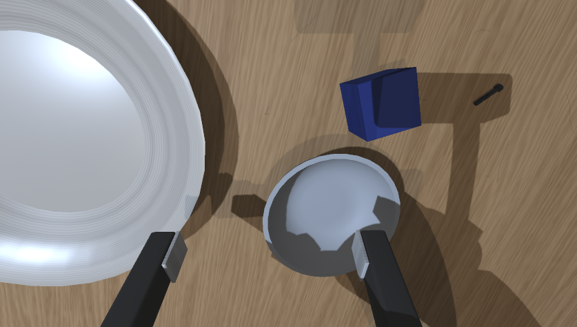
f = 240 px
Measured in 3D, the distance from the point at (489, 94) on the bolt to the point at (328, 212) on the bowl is 13.1 cm.
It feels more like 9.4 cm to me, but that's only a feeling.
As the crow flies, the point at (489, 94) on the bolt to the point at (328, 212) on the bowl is 13.1 cm.
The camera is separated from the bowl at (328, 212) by 17.2 cm.
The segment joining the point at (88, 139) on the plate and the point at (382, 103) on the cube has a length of 16.4 cm.
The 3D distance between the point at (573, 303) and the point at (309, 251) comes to 29 cm.
